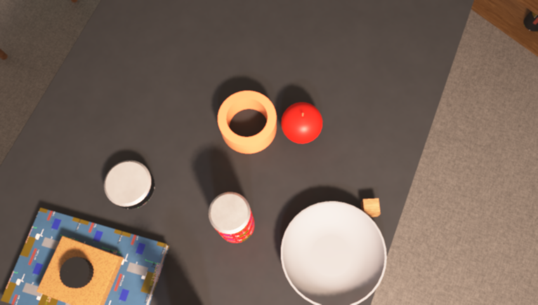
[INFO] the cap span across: 55 millimetres
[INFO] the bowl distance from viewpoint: 834 millimetres
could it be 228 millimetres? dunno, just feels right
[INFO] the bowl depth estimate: 834 millimetres
